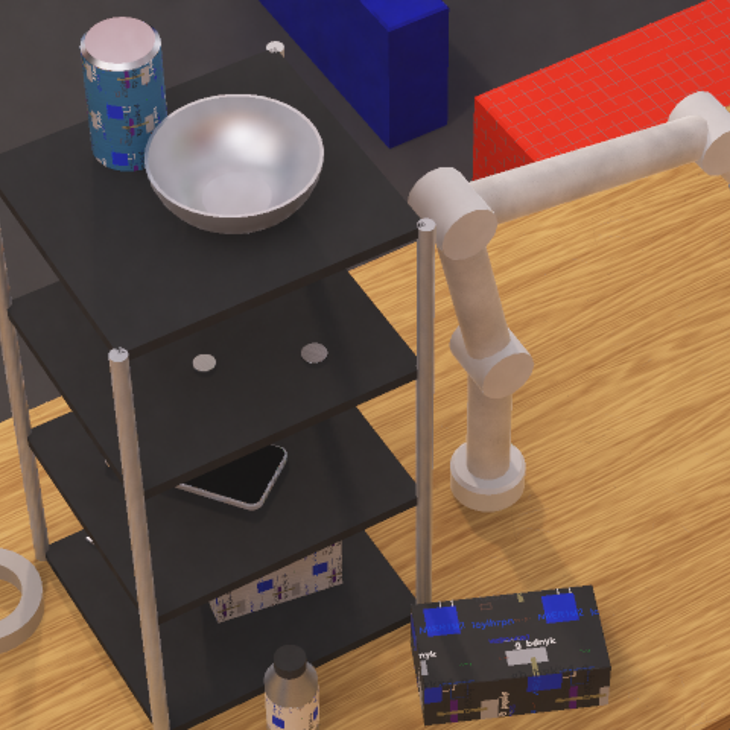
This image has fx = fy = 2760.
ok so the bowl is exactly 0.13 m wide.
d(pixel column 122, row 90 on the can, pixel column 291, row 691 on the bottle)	0.54 m
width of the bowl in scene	0.13 m
